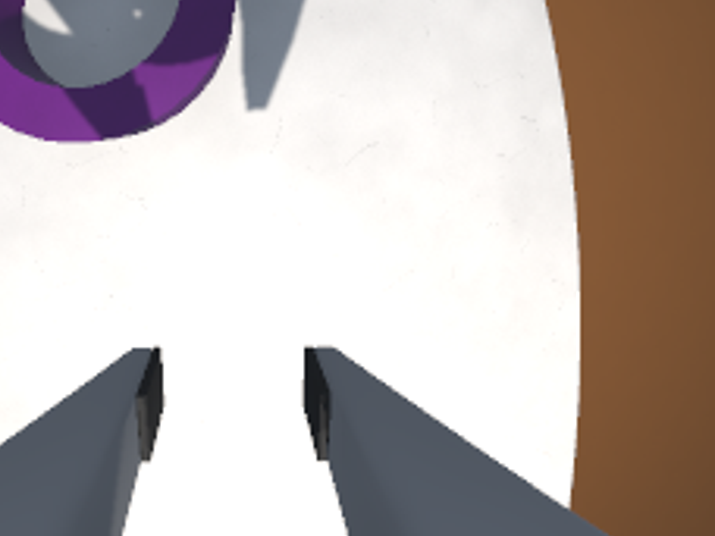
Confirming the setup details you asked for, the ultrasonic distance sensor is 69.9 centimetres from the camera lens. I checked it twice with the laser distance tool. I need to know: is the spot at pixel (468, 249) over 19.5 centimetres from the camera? Yes
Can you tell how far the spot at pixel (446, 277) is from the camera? 27.6 centimetres
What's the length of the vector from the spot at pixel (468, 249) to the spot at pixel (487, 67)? 8.8 centimetres
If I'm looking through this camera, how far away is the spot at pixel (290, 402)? 27.3 centimetres
